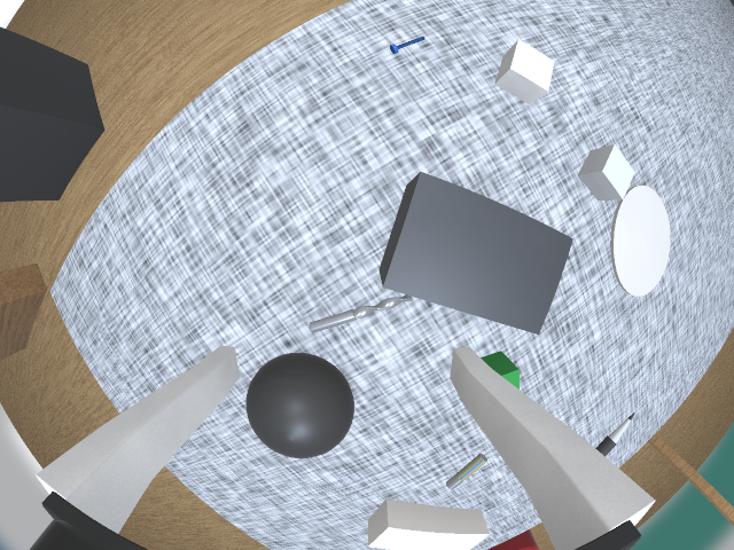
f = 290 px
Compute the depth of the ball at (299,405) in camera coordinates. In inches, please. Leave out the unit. 5.3
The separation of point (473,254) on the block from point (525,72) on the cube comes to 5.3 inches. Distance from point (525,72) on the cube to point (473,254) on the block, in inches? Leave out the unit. 5.3
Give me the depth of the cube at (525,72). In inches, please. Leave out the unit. 5.5
